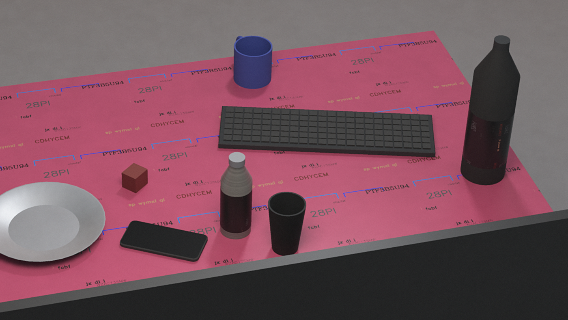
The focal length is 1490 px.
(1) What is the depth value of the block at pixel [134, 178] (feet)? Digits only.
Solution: 9.3
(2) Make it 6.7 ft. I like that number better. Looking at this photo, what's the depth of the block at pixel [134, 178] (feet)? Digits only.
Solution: 9.3
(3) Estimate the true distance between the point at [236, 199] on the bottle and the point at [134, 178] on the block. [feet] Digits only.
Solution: 0.8
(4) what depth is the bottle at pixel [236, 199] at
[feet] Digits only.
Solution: 8.9
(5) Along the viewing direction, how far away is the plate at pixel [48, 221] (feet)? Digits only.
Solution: 9.1
